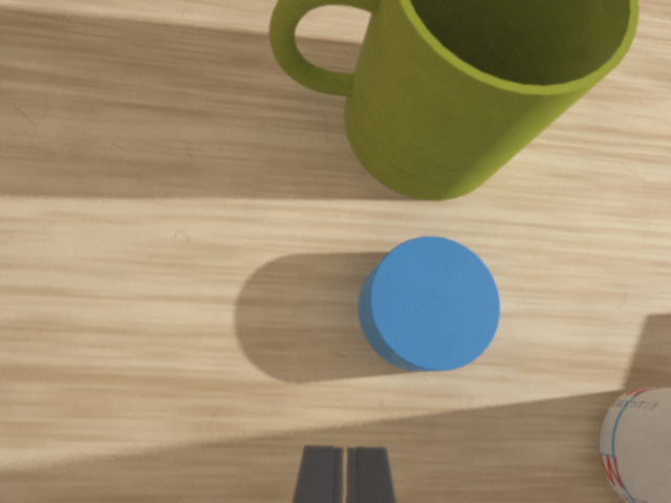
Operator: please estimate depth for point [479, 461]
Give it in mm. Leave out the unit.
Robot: 206
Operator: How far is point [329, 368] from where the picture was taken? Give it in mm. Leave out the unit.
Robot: 207
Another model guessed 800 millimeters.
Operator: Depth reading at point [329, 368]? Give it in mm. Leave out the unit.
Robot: 207
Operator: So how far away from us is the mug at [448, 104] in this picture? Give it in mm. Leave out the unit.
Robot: 160
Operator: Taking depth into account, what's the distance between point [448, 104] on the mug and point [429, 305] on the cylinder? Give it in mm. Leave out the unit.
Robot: 77
